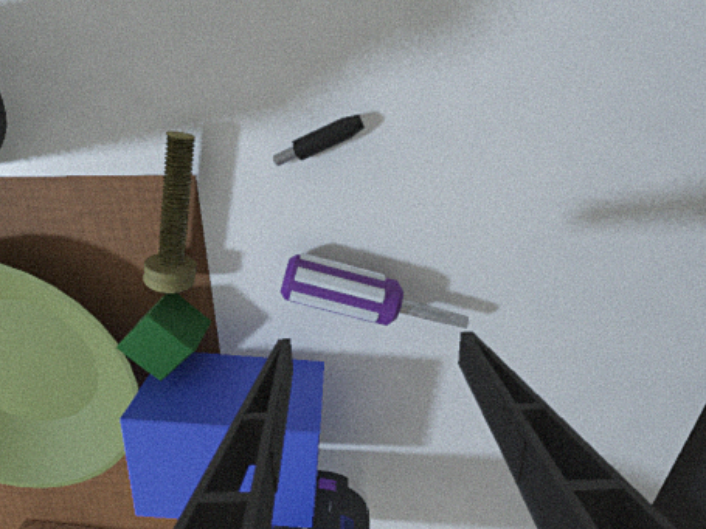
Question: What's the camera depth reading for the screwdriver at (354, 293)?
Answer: Roughly 18.1cm

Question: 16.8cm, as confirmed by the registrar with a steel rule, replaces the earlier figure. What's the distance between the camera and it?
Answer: 16.8cm

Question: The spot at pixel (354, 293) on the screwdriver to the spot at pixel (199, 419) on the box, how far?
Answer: Roughly 8.2cm

